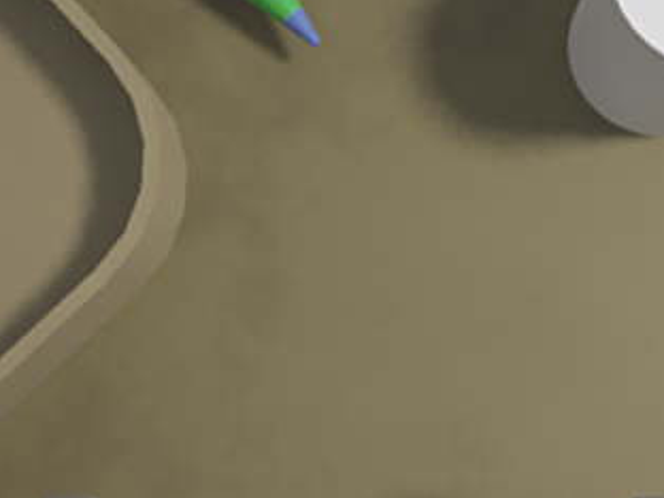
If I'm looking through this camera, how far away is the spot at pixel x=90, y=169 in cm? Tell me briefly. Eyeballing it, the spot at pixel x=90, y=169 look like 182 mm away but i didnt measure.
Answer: Roughly 22 cm.
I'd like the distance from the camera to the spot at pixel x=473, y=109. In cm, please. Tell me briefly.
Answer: Around 21.8 cm.
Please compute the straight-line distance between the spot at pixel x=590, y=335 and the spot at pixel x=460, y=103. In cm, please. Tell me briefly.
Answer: The distance is about 6.2 cm.
